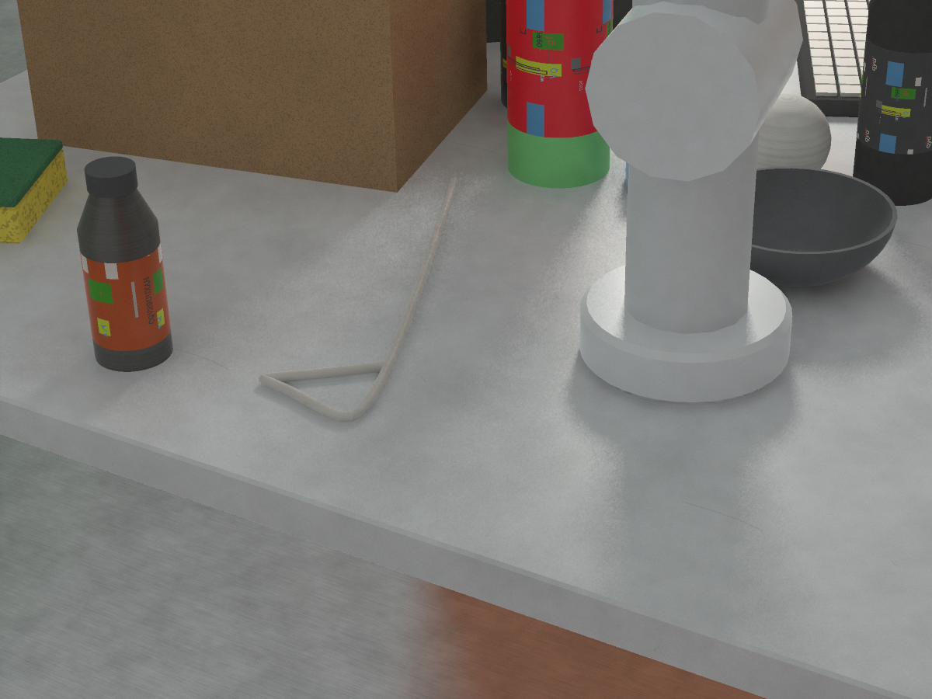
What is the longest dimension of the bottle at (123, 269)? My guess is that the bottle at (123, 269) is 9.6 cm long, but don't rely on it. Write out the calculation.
Distance from the camera ≈ 111.2 cm
Endpoints: (108, 157), (135, 371)
Apparent size = sqrt((135 - 108)^2 + (371 - 157)^2) = 216 px
Focal length ≈ 1840 px
True size = distance from the camera * apparent size / focal length = 111.2 * 216 / 1840 = 13.1 cm
